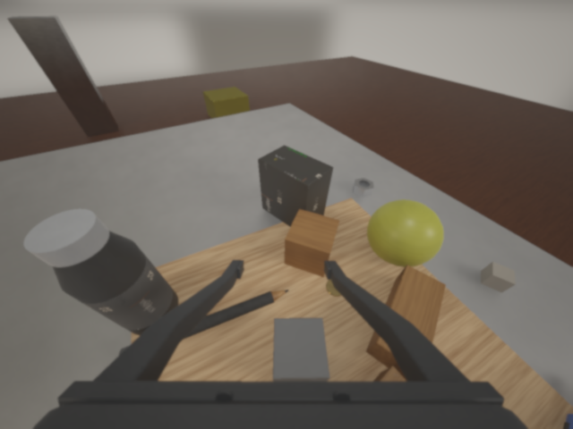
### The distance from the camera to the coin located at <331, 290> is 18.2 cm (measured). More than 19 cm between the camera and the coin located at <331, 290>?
nope

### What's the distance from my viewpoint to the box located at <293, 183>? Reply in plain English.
Depth: 18.9 cm.

